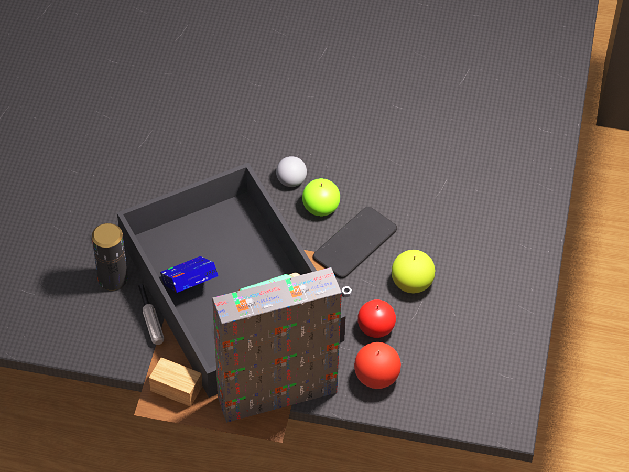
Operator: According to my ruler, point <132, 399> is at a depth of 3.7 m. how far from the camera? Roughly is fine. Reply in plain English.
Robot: The depth is 3.7 m.
